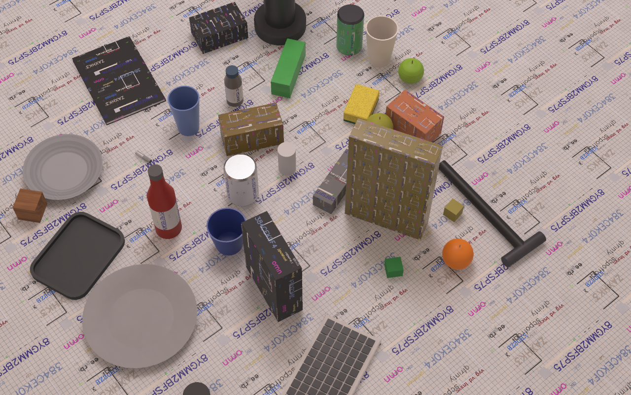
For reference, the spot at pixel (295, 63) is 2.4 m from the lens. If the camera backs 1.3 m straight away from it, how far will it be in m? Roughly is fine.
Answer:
3.7 m
